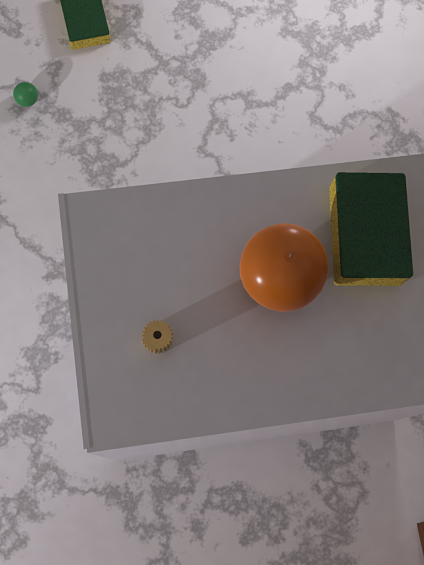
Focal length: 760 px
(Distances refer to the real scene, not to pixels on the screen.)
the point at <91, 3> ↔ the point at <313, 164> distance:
18.3 inches
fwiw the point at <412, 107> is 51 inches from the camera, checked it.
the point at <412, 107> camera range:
51 inches
